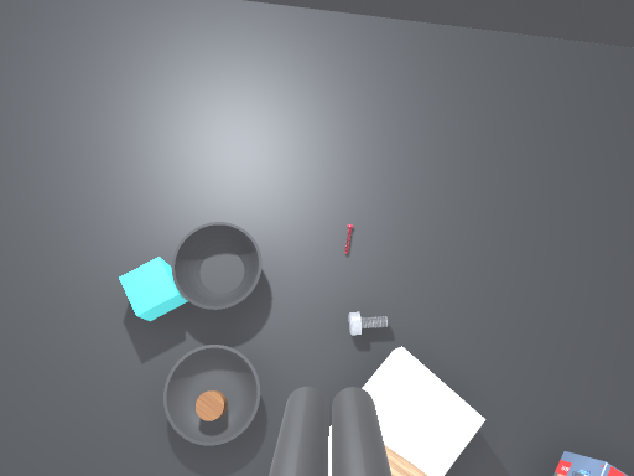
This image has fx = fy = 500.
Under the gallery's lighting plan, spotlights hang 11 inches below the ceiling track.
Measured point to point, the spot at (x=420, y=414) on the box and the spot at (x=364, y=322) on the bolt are 4 inches apart.
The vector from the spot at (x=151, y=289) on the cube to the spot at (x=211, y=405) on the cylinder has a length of 5 inches.
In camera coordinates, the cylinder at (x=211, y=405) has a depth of 19 inches.
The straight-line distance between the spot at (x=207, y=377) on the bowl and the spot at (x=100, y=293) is 6 inches.
